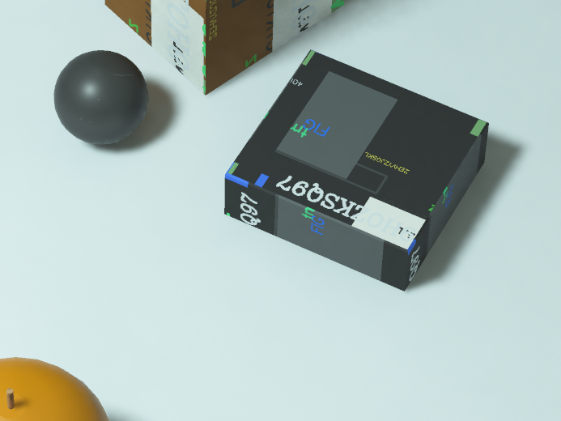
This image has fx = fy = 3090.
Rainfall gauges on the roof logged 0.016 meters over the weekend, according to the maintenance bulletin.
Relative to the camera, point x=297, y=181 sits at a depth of 1.3 meters.
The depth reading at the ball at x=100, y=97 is 1.3 meters.
